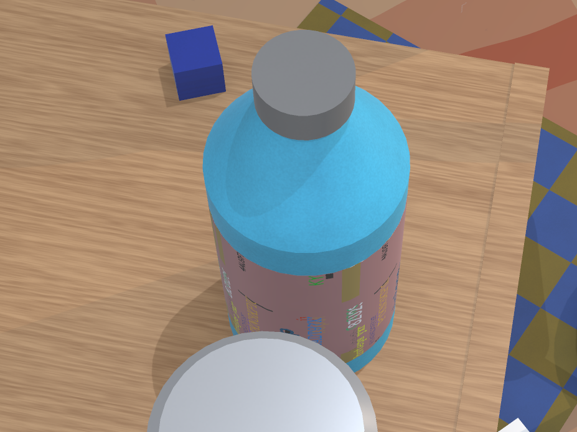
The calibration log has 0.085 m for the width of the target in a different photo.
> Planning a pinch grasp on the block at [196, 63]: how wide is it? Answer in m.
Around 0.021 m.
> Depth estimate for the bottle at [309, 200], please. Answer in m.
Around 0.384 m.
